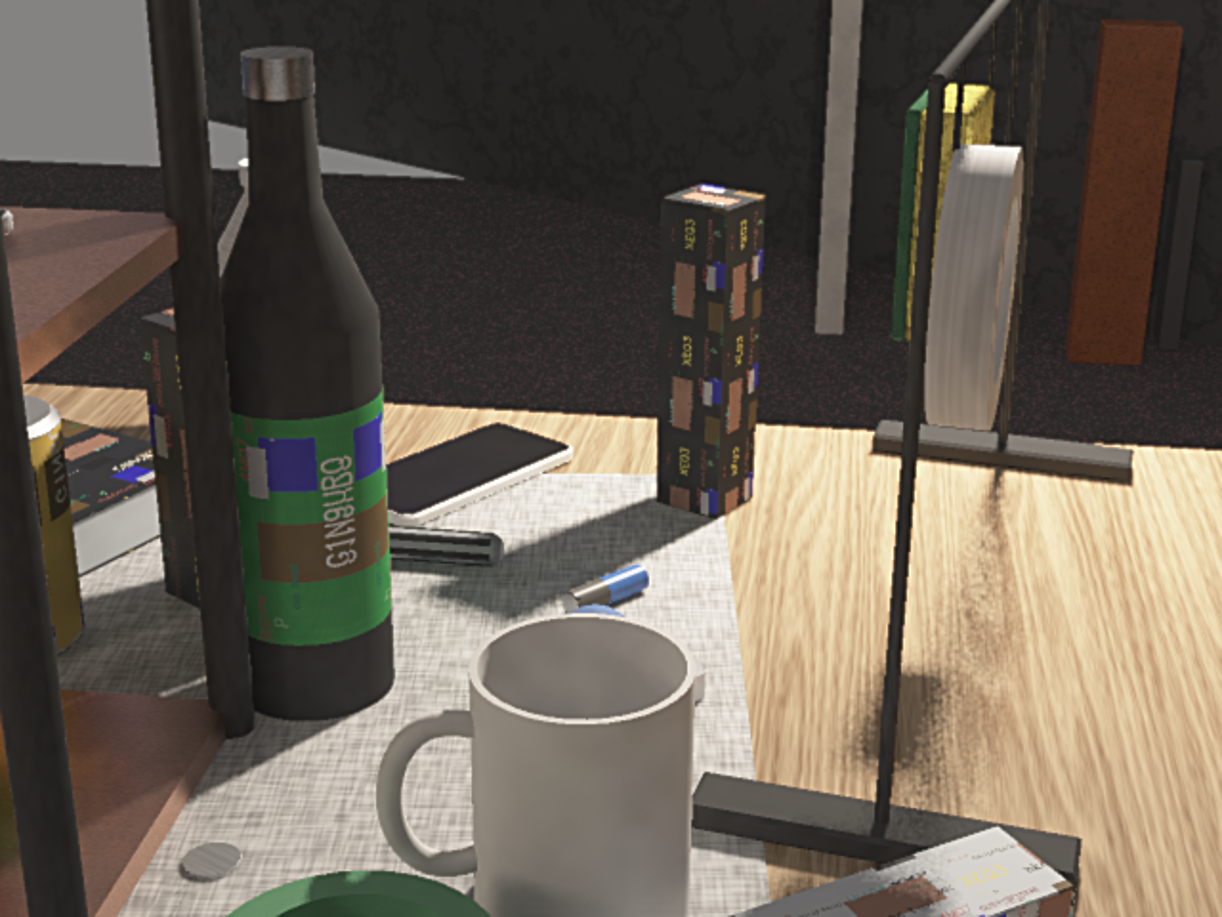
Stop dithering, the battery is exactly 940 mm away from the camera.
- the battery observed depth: 940 mm.
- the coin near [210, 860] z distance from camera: 730 mm.
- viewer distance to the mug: 642 mm.
